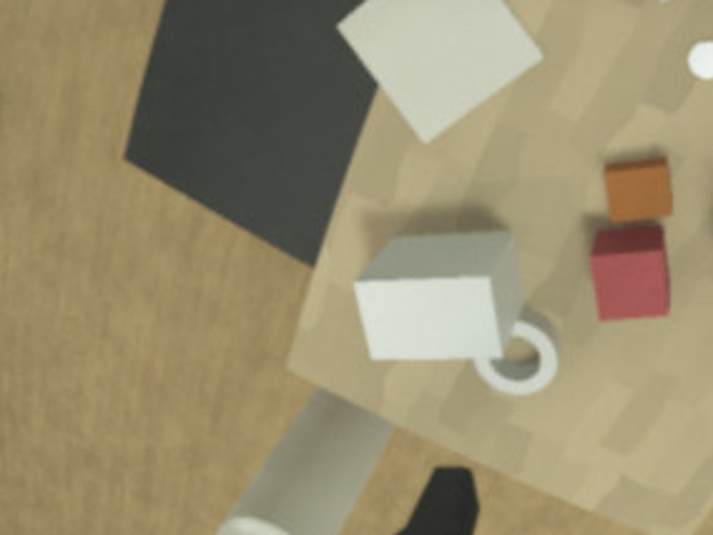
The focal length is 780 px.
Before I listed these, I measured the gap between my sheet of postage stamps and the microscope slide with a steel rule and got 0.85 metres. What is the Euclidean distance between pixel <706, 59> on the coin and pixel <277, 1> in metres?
0.244

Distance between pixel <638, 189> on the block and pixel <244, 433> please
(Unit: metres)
1.242

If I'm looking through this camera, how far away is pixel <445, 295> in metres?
0.398

